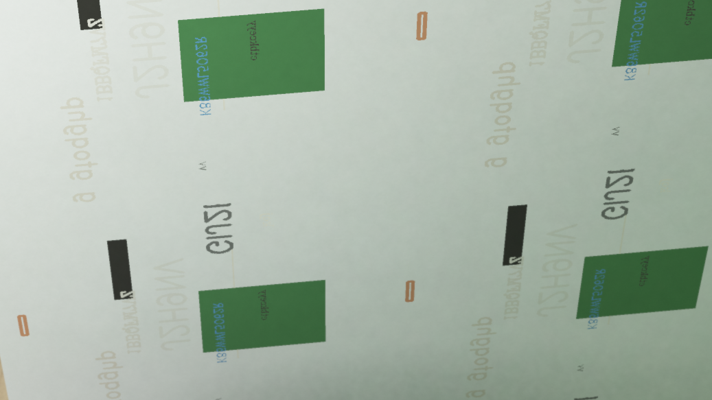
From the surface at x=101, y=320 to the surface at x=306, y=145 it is 6.4 centimetres.
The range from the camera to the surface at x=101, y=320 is 45.4 centimetres.
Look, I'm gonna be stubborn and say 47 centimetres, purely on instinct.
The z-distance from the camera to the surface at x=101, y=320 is 45.4 centimetres.
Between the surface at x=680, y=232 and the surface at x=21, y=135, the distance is 13.5 centimetres.
